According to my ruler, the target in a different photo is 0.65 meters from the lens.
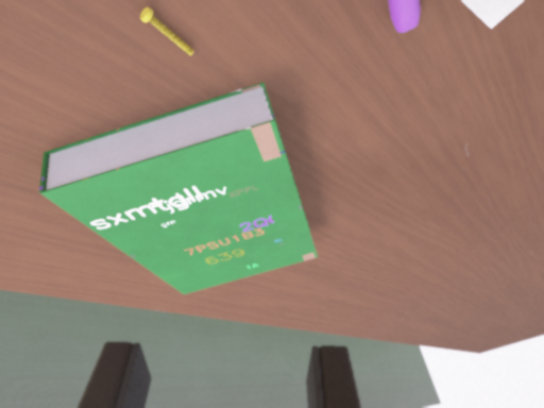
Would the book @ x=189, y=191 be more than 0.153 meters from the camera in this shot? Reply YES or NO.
YES

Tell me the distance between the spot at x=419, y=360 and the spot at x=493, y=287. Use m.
around 1.147 meters

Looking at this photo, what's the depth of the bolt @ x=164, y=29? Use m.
around 0.169 meters

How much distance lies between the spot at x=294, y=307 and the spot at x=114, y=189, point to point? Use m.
around 0.396 meters

